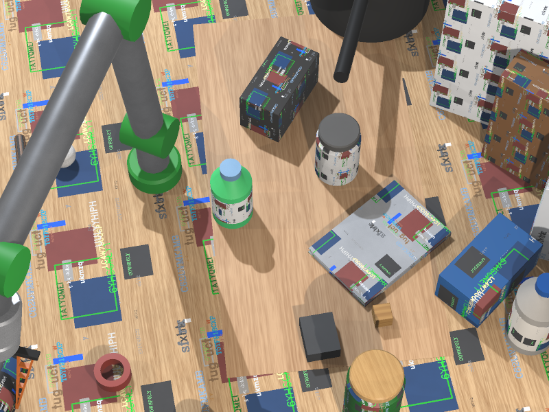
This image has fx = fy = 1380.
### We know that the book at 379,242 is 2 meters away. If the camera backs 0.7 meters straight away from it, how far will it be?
That comes to 2.7 meters.

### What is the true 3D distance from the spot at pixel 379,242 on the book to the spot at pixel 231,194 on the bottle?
The segment joining the spot at pixel 379,242 on the book and the spot at pixel 231,194 on the bottle has a length of 0.2 meters.

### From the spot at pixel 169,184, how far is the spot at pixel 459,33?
The segment joining the spot at pixel 169,184 and the spot at pixel 459,33 has a length of 0.5 meters.

